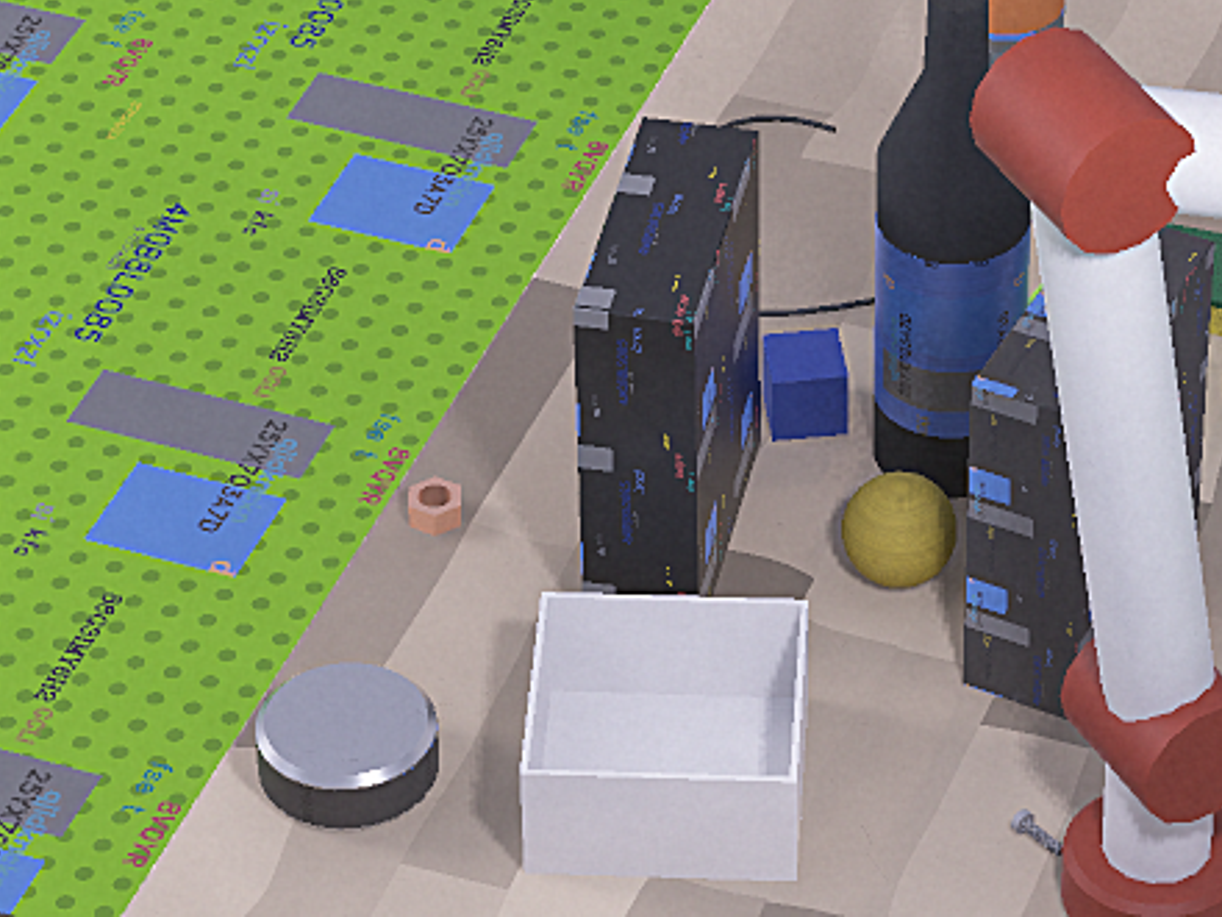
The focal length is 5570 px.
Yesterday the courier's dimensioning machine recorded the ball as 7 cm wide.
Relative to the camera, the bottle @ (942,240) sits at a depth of 339 cm.
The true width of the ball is 7 cm.
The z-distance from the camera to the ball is 341 cm.
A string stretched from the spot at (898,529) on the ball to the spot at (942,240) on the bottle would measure 18 cm.
